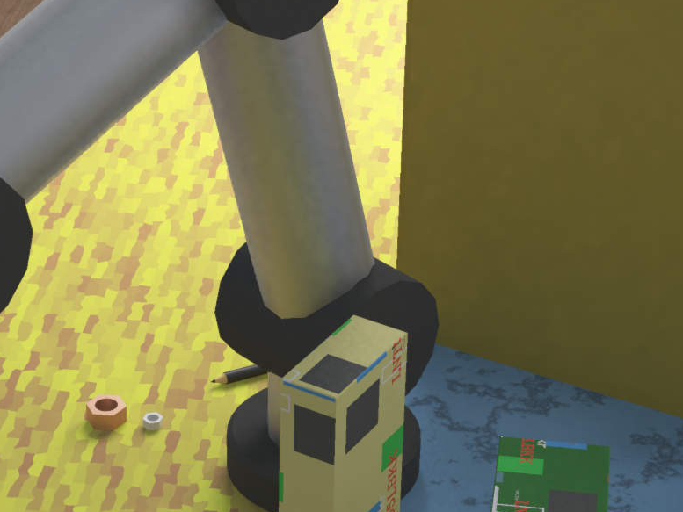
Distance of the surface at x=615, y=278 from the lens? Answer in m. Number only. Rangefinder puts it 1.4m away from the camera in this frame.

1.4

